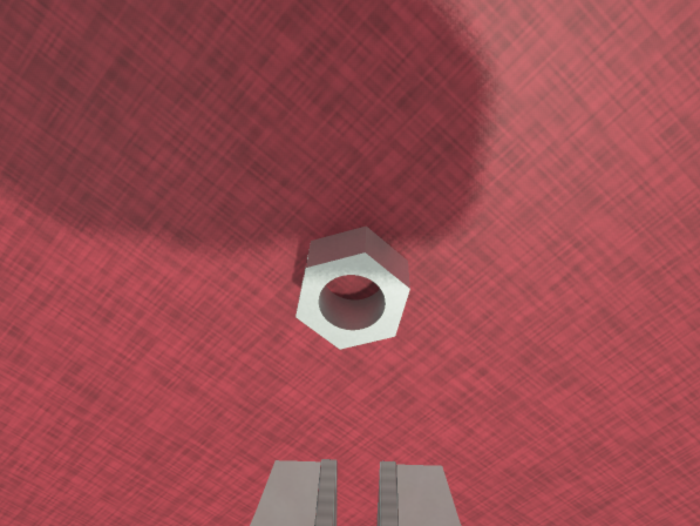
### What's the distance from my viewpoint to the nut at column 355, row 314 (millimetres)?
173 mm

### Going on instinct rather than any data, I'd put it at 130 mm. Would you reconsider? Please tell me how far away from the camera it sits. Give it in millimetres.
173 mm

